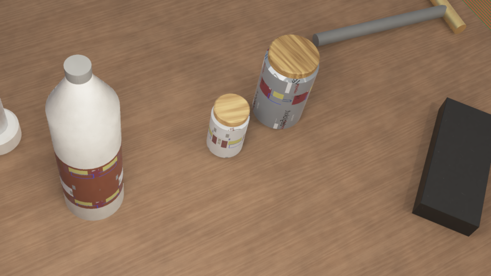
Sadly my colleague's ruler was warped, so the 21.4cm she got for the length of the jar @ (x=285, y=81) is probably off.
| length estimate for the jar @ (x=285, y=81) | 16.5cm |
